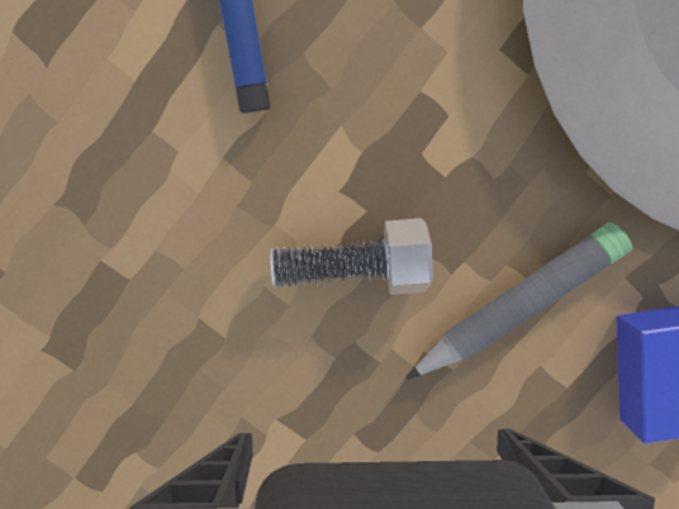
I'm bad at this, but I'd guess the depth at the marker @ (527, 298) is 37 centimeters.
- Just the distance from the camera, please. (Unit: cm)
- 28 centimeters
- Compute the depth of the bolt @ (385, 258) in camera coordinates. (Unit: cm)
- 27 centimeters
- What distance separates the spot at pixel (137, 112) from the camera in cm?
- 28 centimeters
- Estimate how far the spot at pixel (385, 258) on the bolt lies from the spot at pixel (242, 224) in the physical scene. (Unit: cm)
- 7 centimeters
